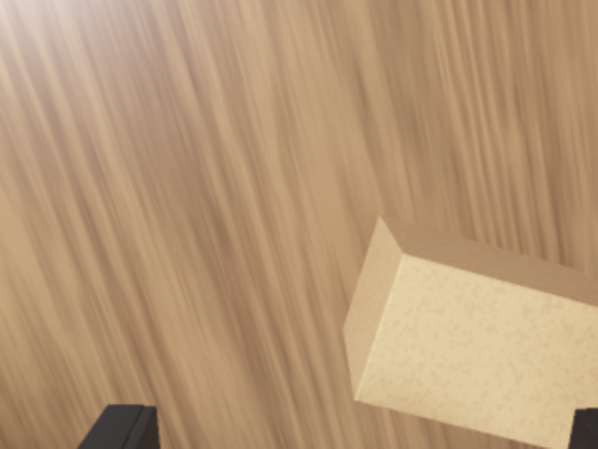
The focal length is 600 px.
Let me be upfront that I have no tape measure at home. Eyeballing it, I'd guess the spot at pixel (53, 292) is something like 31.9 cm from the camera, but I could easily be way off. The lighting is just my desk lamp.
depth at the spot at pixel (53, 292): 26.7 cm
